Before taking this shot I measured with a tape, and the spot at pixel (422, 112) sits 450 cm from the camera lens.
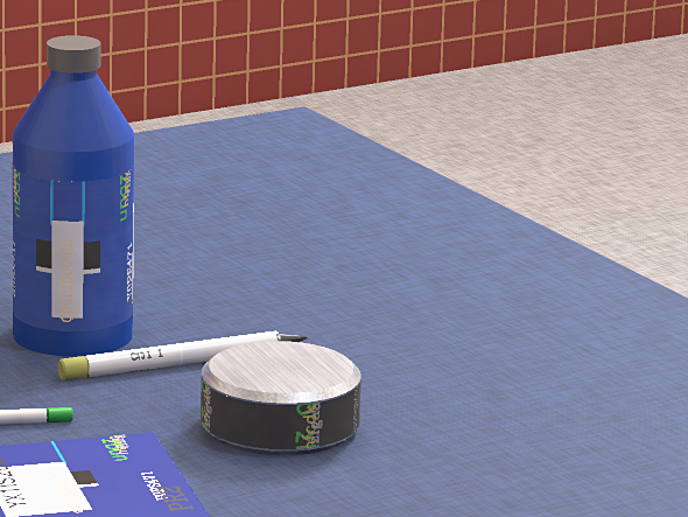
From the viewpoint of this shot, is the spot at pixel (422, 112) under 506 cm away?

yes

